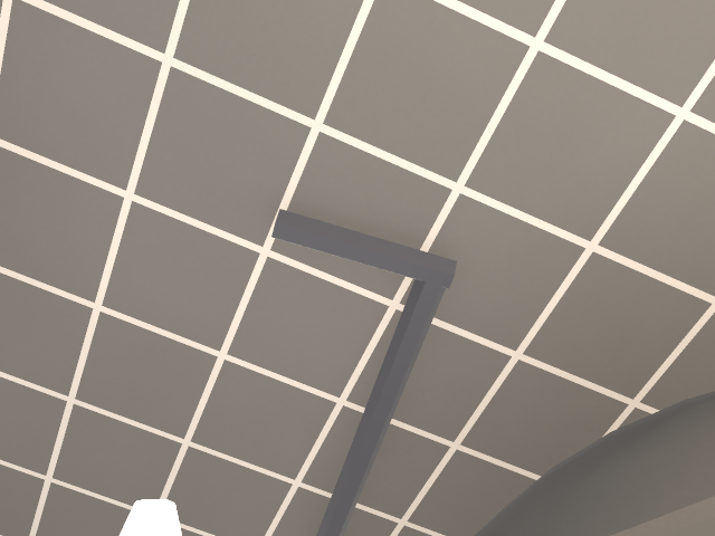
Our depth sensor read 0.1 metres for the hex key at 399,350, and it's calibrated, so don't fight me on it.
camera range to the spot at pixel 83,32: 0.086 metres.
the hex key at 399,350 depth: 0.1 metres.
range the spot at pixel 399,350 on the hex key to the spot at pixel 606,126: 0.041 metres.
